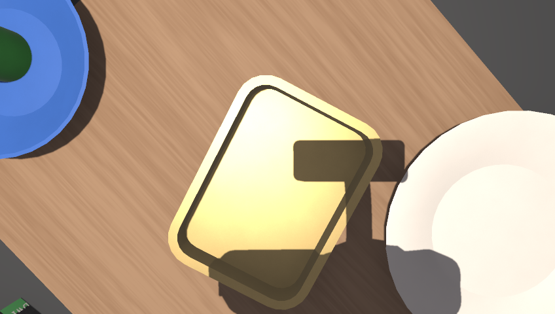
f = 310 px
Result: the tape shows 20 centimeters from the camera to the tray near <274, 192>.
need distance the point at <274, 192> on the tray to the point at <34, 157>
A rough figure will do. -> 16 centimeters
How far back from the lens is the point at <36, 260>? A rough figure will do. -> 21 centimeters
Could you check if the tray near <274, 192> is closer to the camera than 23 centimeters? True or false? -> true
